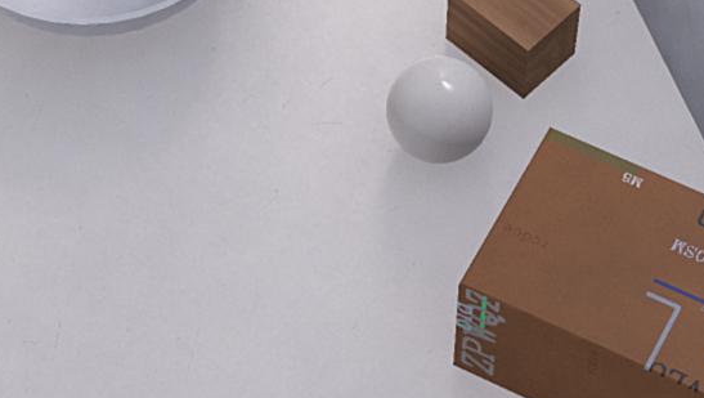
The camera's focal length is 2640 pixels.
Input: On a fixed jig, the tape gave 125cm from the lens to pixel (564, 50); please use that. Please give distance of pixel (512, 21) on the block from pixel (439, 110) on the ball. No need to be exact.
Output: 6cm.
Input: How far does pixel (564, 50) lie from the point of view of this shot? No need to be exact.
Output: 125cm.
